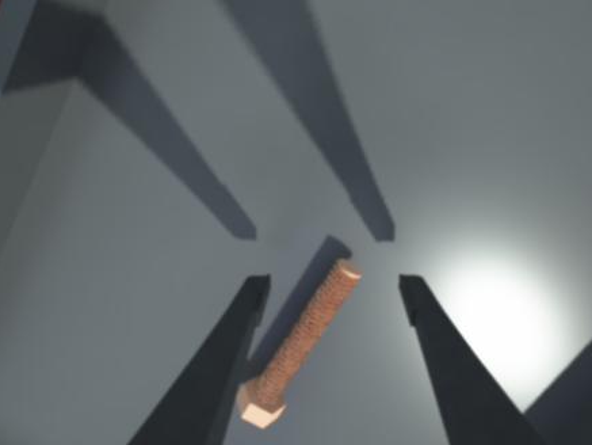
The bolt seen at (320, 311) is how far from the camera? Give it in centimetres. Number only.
12.5
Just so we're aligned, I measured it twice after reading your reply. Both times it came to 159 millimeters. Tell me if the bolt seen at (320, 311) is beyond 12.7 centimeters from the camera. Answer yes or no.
yes
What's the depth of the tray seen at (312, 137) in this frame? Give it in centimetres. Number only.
15.1
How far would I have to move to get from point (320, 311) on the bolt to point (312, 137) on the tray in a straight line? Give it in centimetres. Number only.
6
